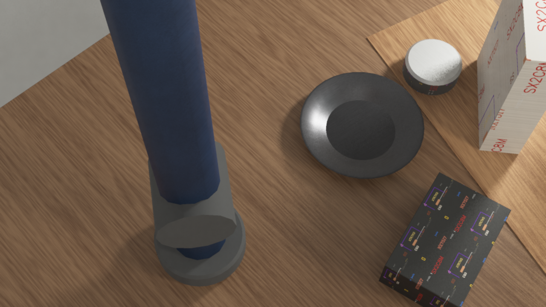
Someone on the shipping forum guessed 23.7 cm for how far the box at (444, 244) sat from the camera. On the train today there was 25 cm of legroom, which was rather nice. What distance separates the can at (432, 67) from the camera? 111.2 cm
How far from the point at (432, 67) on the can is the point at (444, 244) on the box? 29.2 cm
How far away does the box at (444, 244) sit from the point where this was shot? 95.3 cm
